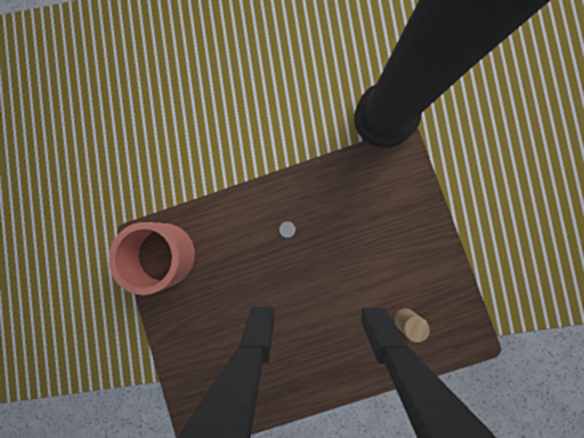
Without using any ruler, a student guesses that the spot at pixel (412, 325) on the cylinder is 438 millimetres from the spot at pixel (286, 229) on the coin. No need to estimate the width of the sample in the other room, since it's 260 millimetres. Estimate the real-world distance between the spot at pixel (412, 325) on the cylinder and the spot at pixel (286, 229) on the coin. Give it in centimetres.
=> 20.4
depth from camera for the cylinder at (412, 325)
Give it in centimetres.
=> 32.1
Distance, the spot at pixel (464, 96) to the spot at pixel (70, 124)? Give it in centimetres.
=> 59.9
